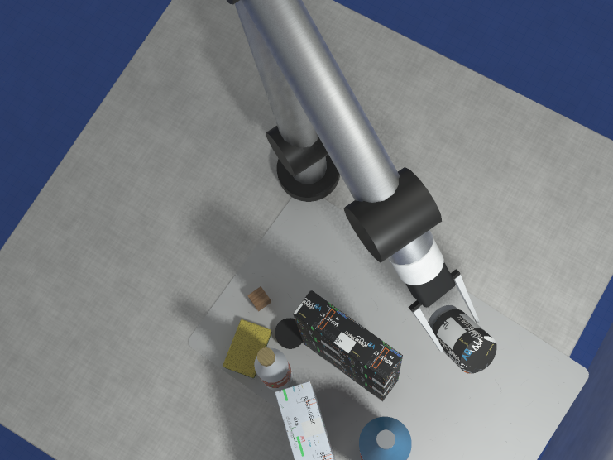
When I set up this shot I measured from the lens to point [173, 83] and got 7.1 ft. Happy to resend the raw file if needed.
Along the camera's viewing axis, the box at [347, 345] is 5.5 ft out.
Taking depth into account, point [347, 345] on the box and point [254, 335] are 1.1 ft apart.
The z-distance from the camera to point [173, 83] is 7.1 ft.
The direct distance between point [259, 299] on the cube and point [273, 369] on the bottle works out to 0.7 ft.
